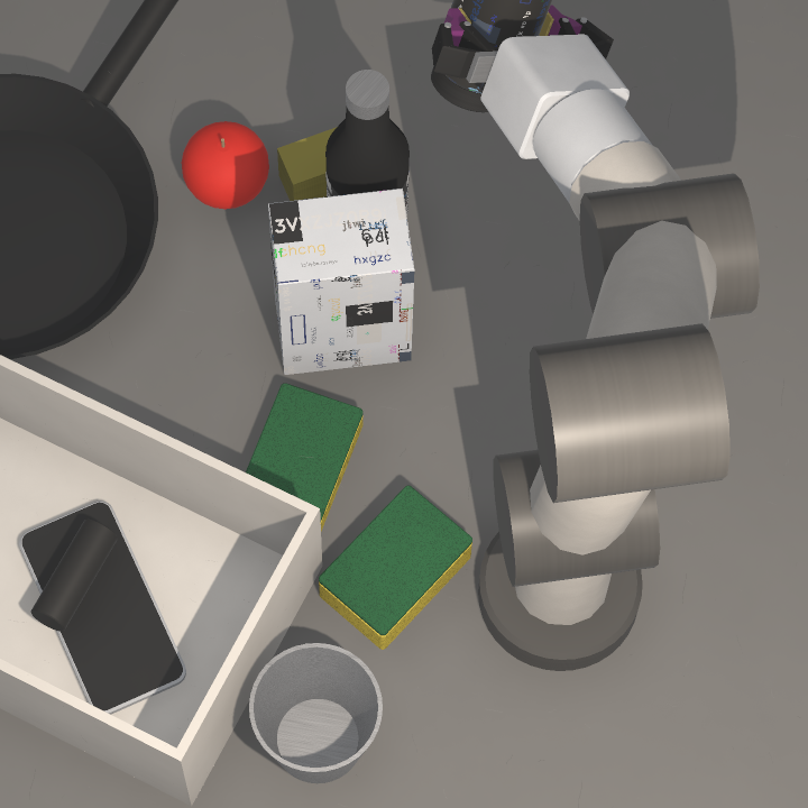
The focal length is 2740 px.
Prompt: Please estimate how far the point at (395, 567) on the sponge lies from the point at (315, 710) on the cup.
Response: 0.12 metres

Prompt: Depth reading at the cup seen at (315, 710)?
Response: 1.94 metres

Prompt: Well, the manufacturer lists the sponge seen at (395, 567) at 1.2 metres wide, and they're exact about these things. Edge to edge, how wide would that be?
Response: 1.2 metres can't be right. It looks like about 0.07 metres.

